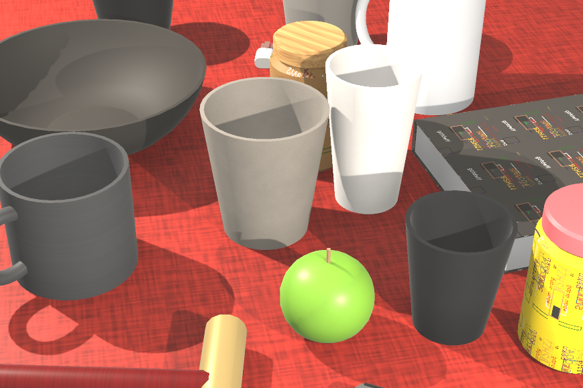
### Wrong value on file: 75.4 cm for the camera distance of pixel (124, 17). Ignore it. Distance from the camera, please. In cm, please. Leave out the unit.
97.7

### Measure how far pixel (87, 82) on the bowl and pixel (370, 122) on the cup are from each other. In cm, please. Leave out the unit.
31.1

